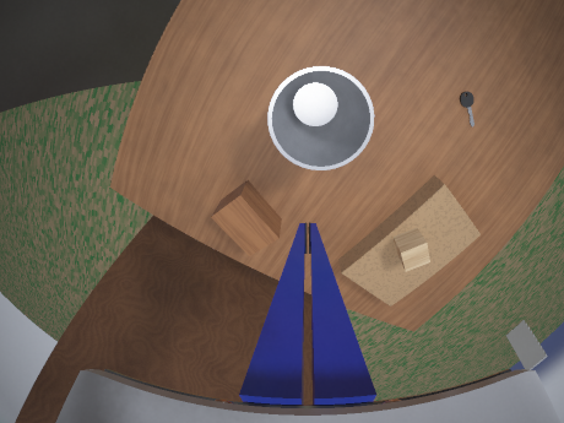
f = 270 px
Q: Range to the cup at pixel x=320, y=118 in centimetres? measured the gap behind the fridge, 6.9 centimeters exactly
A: 27.3 cm
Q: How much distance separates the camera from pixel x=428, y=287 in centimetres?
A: 39 cm
